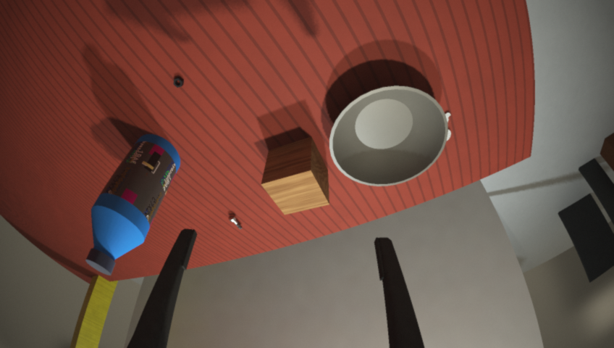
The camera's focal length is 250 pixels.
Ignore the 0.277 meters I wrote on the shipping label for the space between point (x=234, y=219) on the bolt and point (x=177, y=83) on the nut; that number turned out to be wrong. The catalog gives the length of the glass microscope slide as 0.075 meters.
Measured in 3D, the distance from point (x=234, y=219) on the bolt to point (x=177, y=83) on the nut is 0.216 meters.
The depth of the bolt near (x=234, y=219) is 0.364 meters.
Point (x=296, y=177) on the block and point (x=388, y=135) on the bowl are 0.109 meters apart.
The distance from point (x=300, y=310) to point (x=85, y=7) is 0.847 meters.
